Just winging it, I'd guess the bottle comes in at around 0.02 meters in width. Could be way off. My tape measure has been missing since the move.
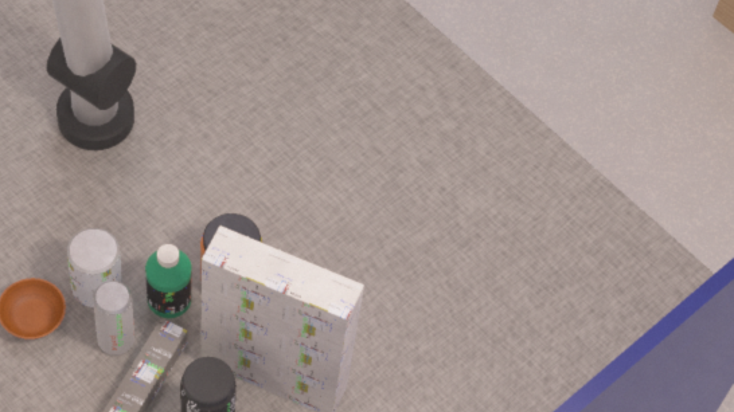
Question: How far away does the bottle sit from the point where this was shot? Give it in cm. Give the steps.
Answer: Physical span ≈ 6.2 cm
Endpoints: (147, 281), (191, 281)
Span in the image = 191 − 147 = 44 px
Focal length ≈ 1810 px
Distance from the camera = focal length × physical span / span in the image = 1810 × 6.2 / 44 = 255.0 cm
